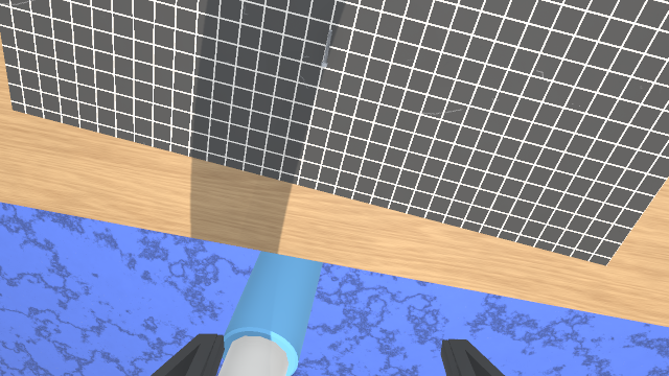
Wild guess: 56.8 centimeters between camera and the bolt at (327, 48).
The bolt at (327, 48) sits 35.4 centimeters from the camera.
